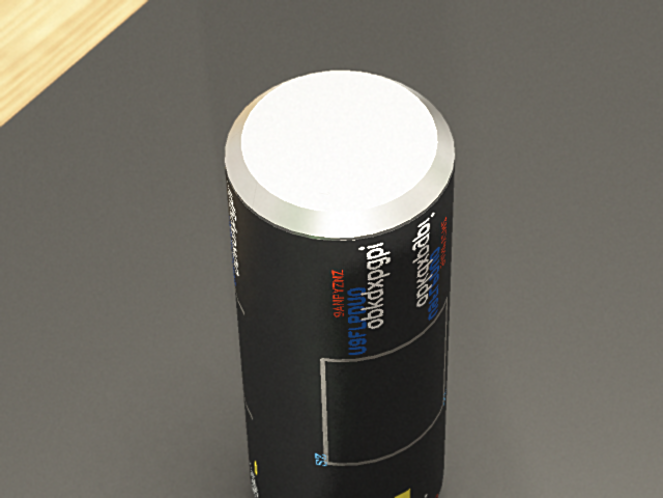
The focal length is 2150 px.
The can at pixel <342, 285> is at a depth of 0.49 meters.
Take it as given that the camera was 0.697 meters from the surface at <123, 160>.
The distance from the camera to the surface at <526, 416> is 0.626 meters.
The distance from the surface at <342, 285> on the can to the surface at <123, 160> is 0.206 meters.
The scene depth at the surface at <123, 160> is 0.697 meters.
